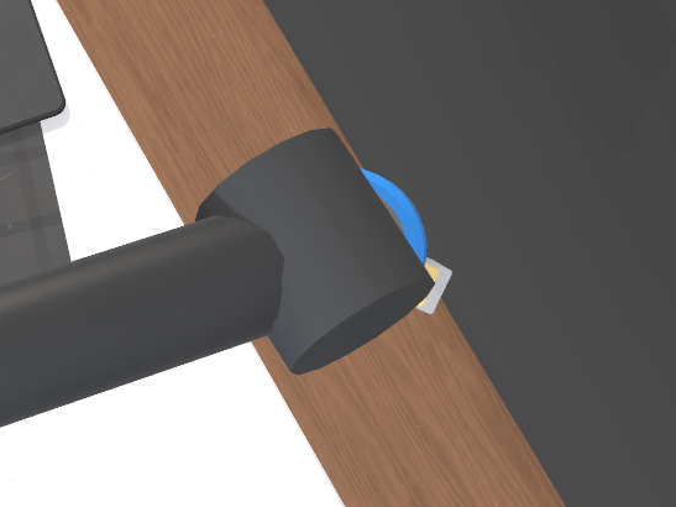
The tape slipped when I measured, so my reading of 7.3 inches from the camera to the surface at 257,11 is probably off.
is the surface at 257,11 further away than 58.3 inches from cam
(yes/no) yes
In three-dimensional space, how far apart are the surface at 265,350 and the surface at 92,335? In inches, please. Straight line: 49.7 inches.
